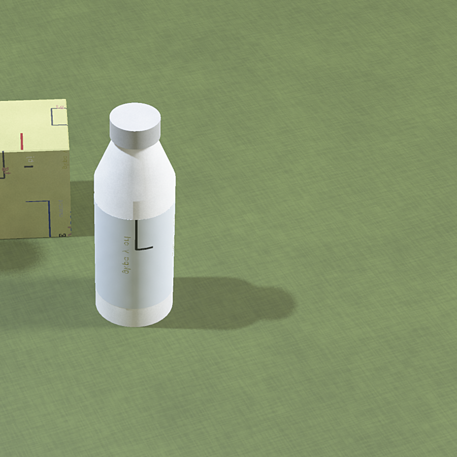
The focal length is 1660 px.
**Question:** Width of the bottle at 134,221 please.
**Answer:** 48 millimeters.

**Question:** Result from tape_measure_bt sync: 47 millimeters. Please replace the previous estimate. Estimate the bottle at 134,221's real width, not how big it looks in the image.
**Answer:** 47 millimeters.

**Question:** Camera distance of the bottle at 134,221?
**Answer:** 965 millimeters.

